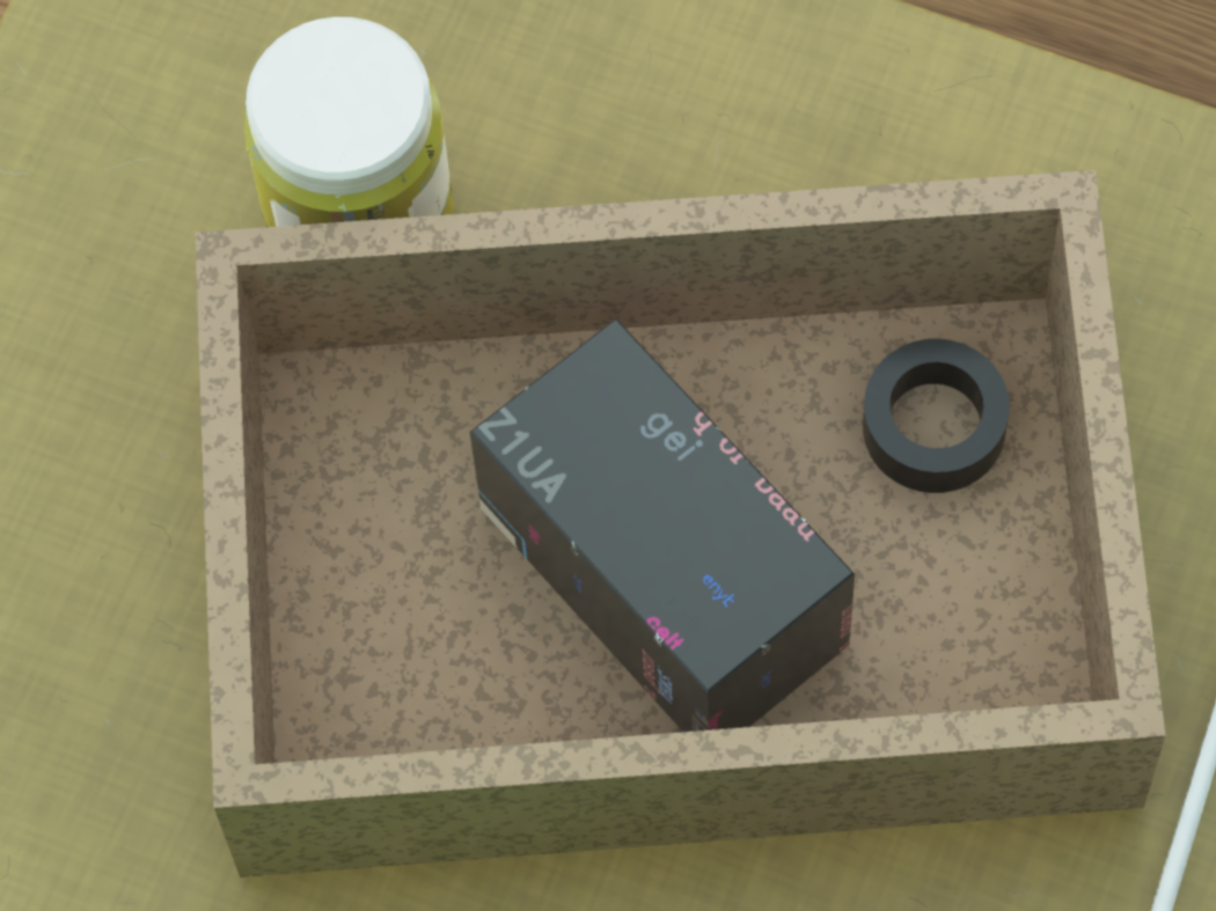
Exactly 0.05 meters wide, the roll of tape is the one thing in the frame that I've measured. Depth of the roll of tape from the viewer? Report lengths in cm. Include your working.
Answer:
True span = 5.0 cm (given)
Edge pixels: (864, 407), (1007, 424)
Span in pixels = √((1007 - 864)² + (424 - 407)²) = 144 px
Focal length ≈ 4180 px
Depth = focal length × true span / span in pixels = 4180 × 5.0 / 144 = 145.1 cm
